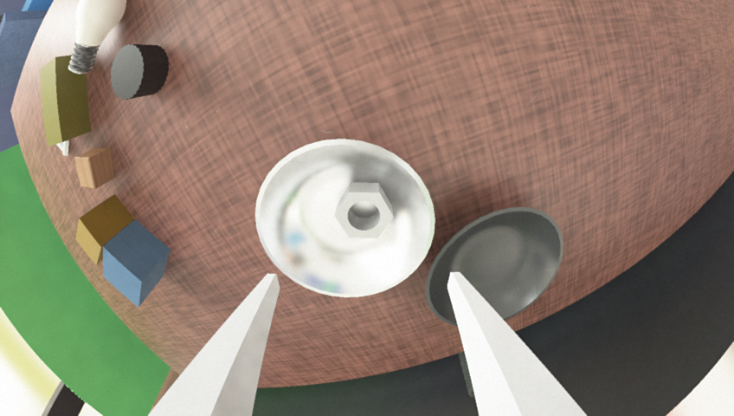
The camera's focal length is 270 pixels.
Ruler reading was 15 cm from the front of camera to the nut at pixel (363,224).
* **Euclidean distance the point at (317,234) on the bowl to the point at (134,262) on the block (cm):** 14
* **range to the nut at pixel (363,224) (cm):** 15
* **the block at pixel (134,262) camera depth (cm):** 14
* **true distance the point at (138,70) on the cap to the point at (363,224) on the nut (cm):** 16
